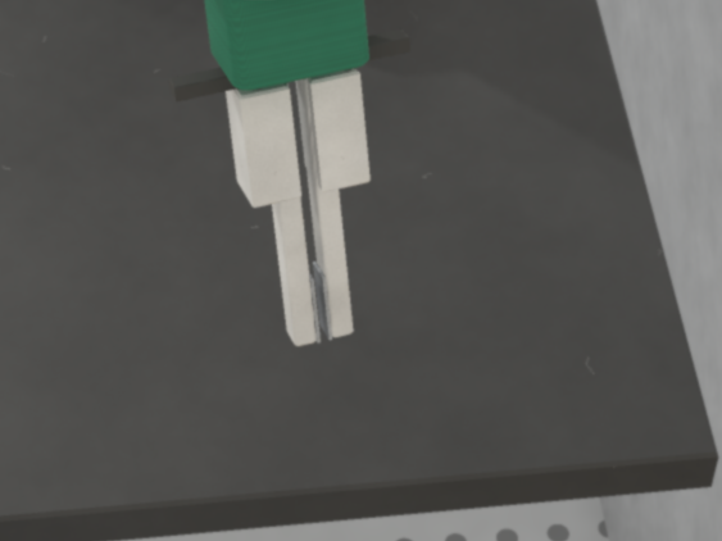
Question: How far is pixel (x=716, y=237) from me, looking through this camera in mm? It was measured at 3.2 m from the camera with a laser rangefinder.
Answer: 3200 millimeters from the camera.

